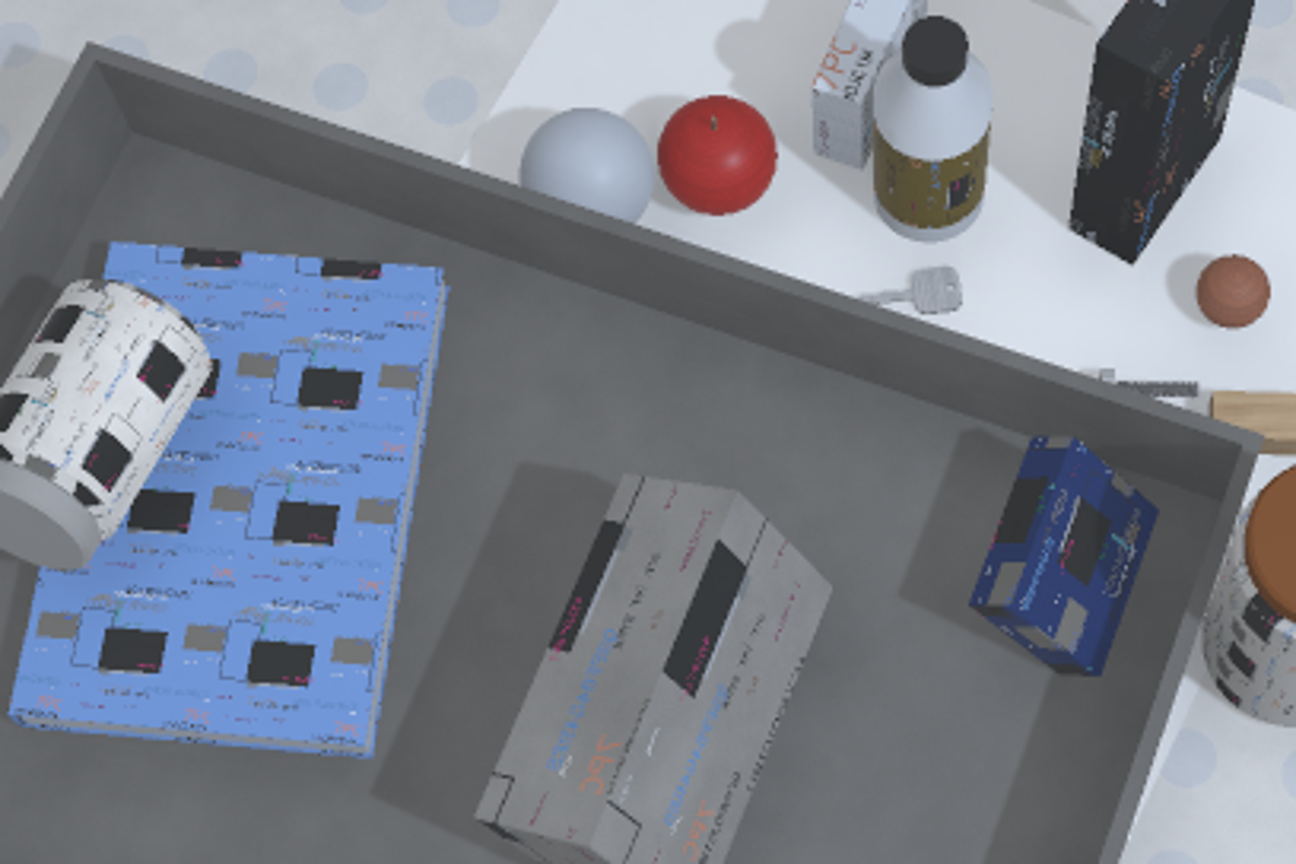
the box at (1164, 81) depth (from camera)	117 cm
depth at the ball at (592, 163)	129 cm
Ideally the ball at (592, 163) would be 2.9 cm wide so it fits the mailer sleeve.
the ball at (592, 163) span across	6.1 cm
